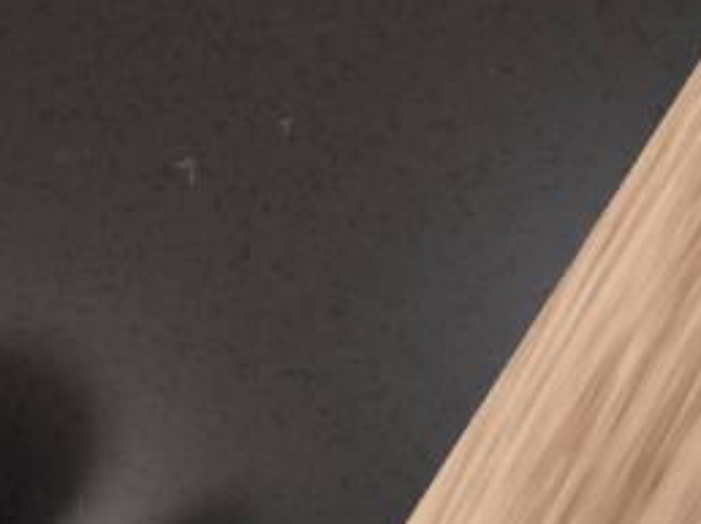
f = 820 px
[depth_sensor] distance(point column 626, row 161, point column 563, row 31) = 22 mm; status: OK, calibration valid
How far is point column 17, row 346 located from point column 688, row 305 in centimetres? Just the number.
10.5
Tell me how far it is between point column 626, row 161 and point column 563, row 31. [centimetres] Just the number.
2.2
